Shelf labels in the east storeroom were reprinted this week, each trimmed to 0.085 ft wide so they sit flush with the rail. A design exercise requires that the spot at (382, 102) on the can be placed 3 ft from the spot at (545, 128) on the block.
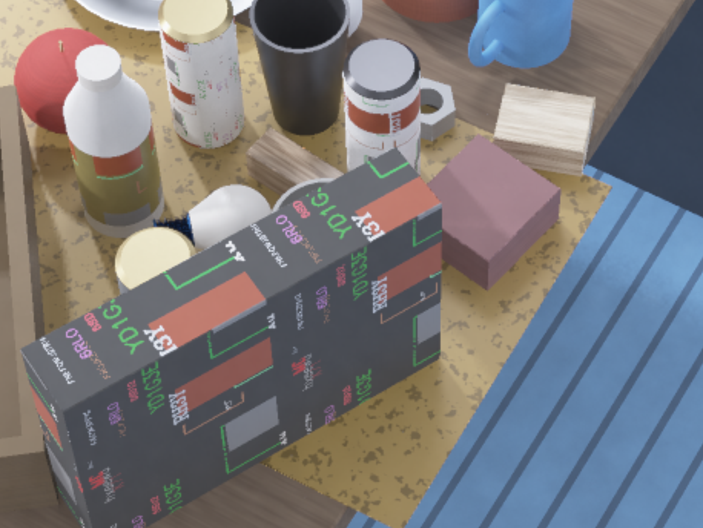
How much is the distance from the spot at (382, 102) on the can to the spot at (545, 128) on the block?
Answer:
approximately 0.5 ft
